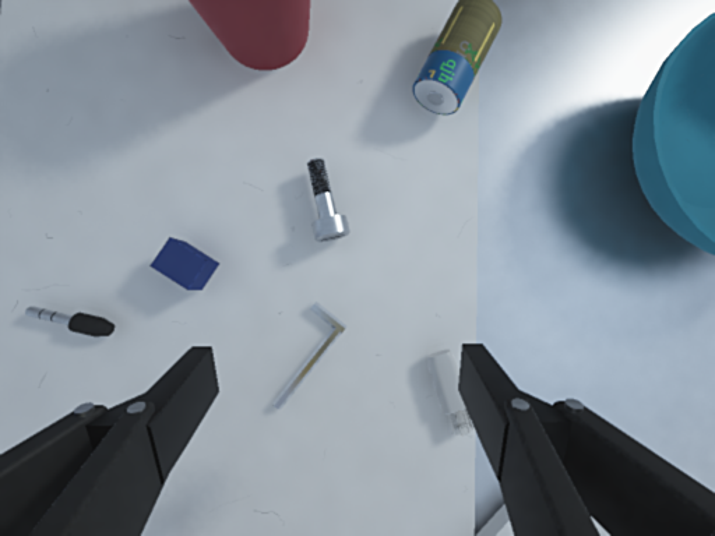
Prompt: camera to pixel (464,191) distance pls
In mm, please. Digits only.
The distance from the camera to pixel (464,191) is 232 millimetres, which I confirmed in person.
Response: 232

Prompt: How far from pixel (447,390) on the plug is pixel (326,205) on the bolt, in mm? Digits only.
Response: 137

